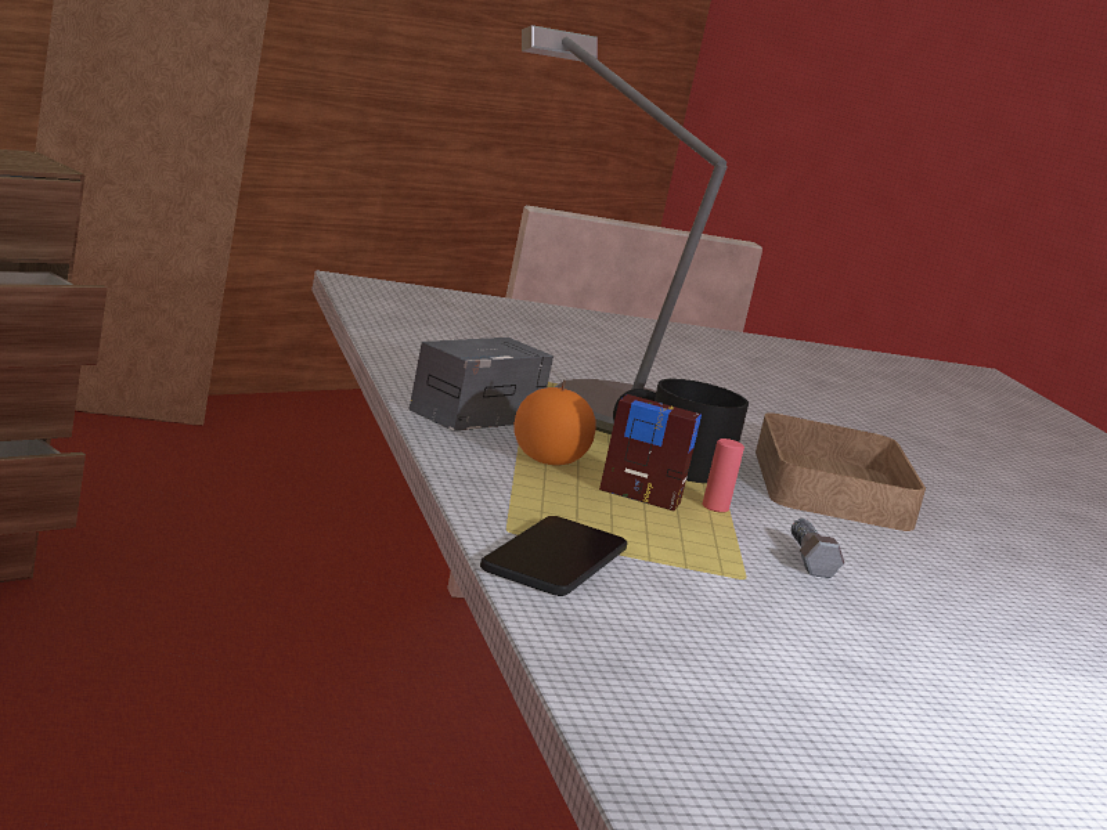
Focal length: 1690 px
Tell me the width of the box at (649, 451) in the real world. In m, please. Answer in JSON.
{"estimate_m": 0.07}

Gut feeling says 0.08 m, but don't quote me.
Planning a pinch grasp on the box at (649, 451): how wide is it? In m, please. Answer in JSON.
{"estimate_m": 0.07}

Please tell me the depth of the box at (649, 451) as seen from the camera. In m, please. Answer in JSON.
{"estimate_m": 1.52}

